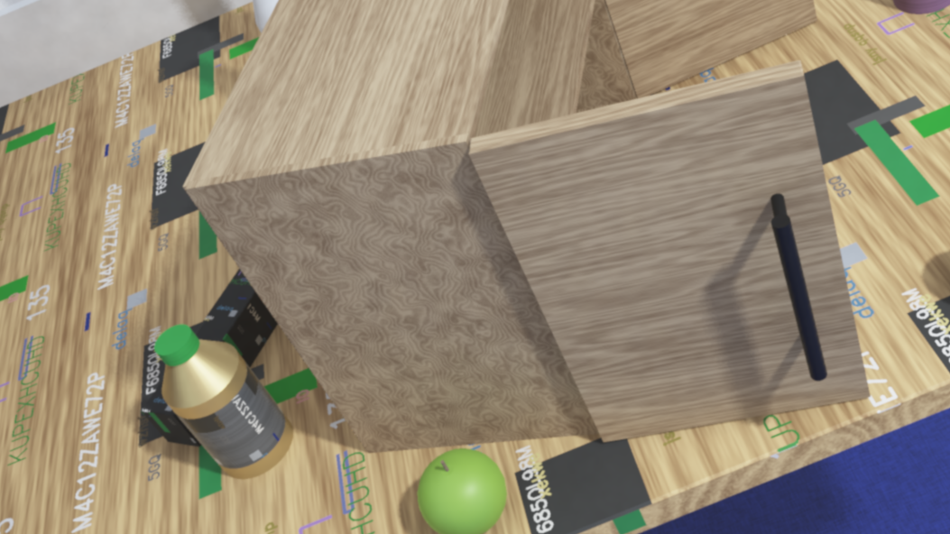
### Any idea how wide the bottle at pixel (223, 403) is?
around 63 millimetres

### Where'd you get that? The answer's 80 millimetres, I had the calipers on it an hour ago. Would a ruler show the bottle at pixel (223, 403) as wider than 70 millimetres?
yes

